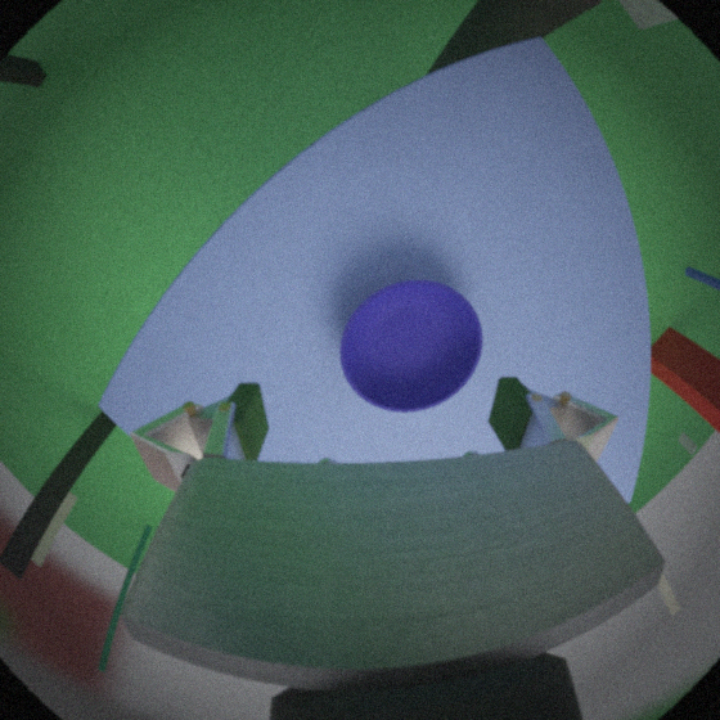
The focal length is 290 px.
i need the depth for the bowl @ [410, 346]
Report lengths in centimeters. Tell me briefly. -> 21.3 cm from the camera.
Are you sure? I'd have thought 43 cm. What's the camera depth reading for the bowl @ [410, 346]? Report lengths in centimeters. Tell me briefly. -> Close to 21.3 cm.
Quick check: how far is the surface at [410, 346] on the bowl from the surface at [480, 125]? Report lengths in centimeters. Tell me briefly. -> ~17.2 cm
